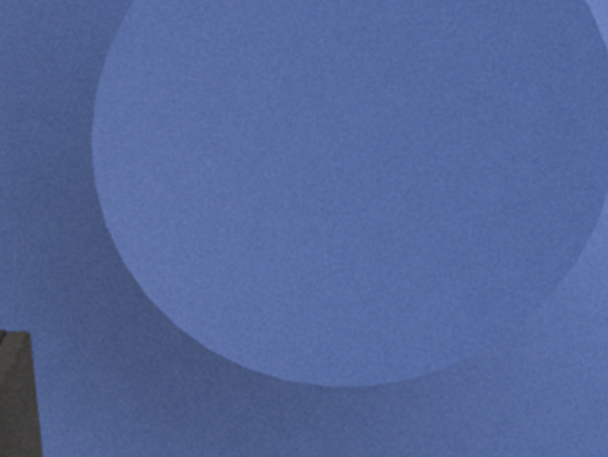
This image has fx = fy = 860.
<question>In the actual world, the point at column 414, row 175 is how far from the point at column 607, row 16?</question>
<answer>Approx. 41 millimeters.</answer>
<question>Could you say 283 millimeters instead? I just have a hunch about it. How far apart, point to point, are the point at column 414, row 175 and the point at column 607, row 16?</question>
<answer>Approx. 41 millimeters.</answer>
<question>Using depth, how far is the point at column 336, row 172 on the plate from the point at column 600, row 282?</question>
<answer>Approx. 53 millimeters.</answer>
